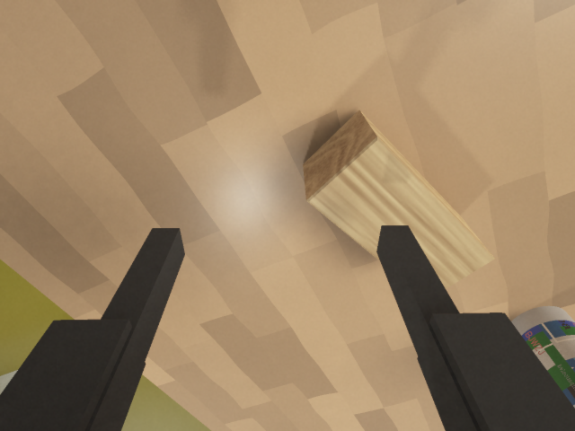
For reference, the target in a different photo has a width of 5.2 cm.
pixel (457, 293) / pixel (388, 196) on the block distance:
15.7 cm
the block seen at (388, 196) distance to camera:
17.2 cm
